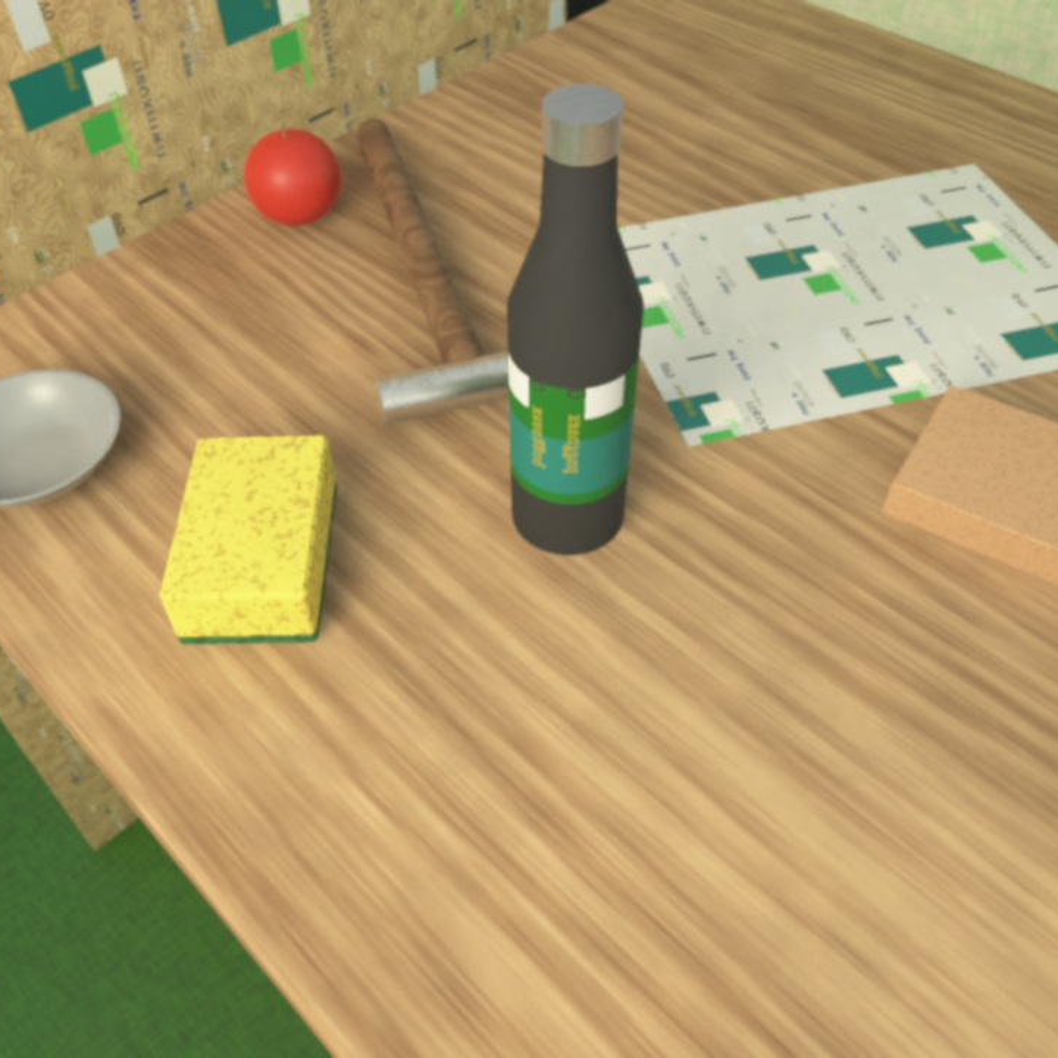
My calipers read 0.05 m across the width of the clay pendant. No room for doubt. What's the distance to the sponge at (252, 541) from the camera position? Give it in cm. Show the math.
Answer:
Physical size: about 7.4 cm
Endpoints: (177, 531), (329, 549)
Size in pixels = sqrt((329 - 177)^2 + (549 - 531)^2) = 153 px
Focal length: about 1100 px
Distance from the camera = focal length * physical size / size in pixels = 1100 * 7.4 / 153 = 53.2 cm
